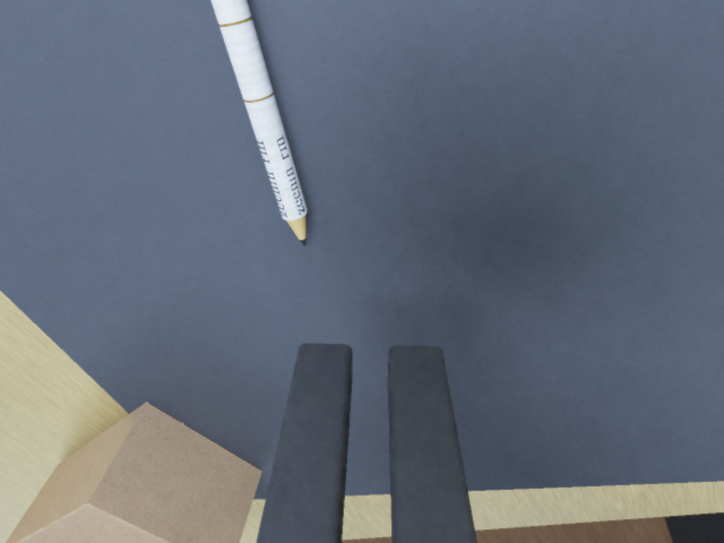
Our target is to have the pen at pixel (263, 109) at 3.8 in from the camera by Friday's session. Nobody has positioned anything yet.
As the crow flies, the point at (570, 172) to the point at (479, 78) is 1.5 in.
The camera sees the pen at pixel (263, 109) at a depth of 4.9 in.
